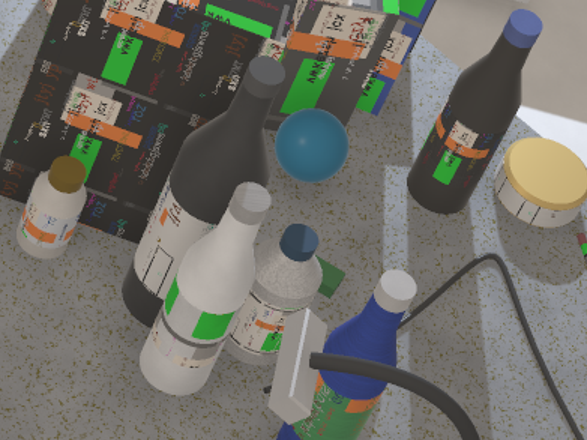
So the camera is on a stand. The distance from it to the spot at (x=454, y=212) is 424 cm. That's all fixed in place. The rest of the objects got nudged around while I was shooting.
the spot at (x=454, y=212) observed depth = 424 cm
